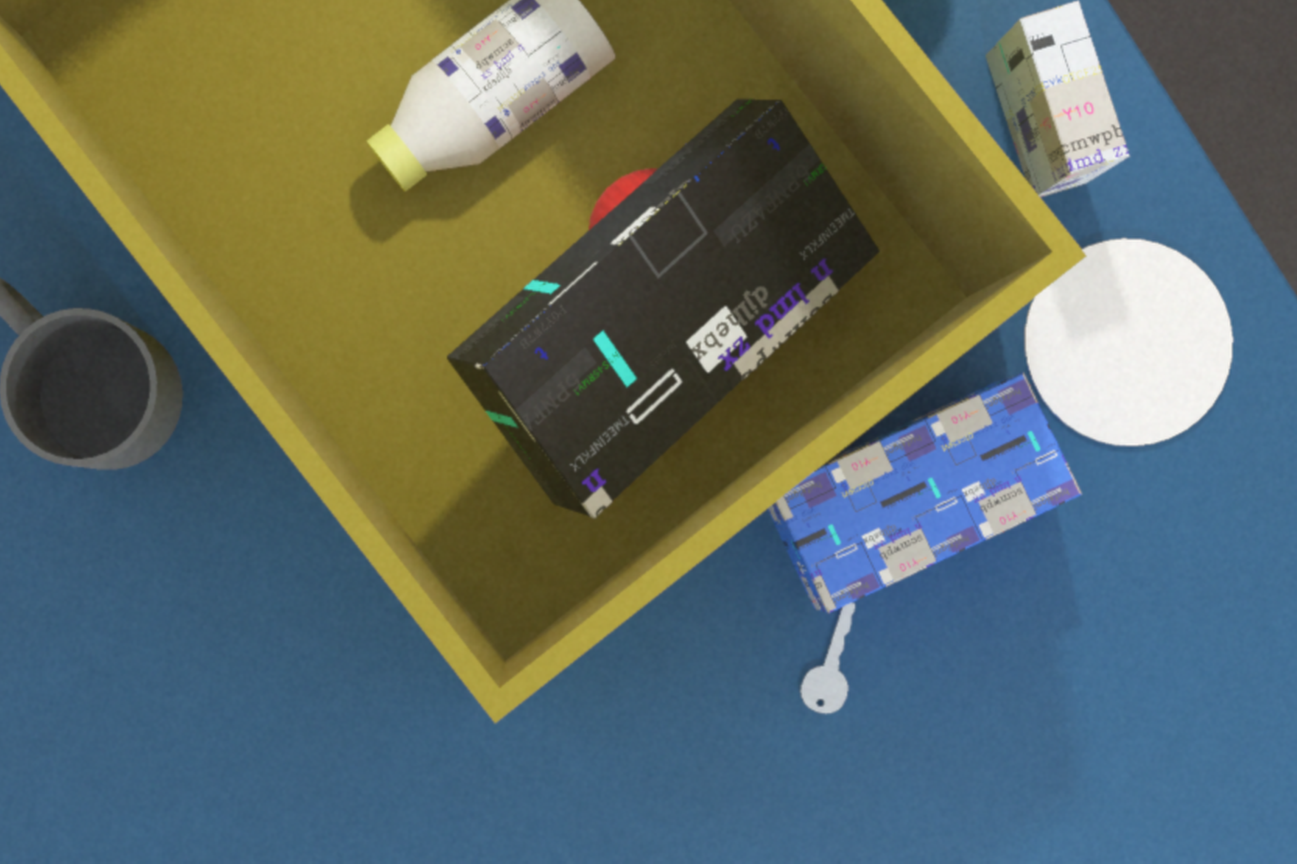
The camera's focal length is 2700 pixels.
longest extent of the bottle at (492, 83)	0.12 m
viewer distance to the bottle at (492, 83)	1.25 m
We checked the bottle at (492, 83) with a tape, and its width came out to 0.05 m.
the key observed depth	1.28 m
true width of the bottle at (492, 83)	0.05 m
